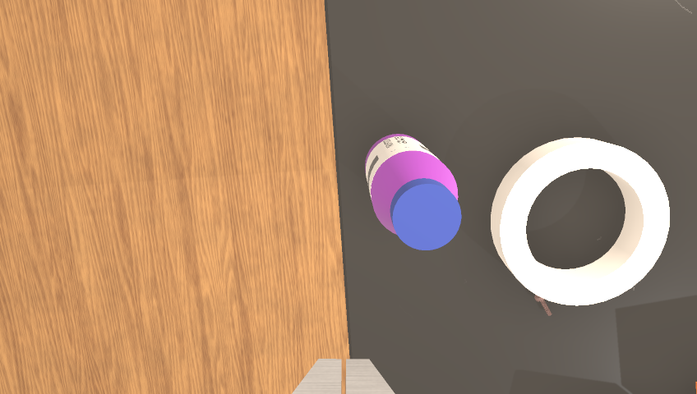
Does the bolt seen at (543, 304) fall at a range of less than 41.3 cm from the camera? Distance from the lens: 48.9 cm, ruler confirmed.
nope

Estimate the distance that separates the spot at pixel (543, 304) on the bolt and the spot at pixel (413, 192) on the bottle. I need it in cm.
~25.2 cm

